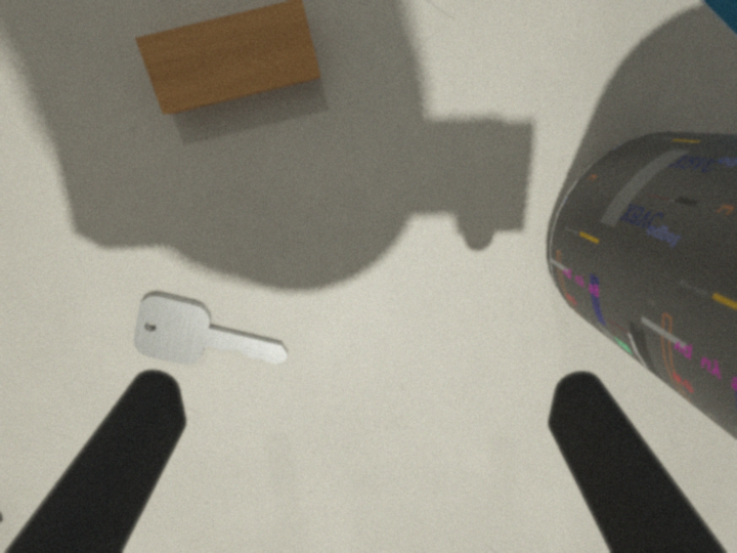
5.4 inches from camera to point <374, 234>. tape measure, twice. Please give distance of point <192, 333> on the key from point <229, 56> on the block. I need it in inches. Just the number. 3.1
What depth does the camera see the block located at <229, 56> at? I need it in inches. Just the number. 4.3
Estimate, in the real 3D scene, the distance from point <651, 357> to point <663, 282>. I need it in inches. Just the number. 0.8
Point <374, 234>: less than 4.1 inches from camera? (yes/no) no
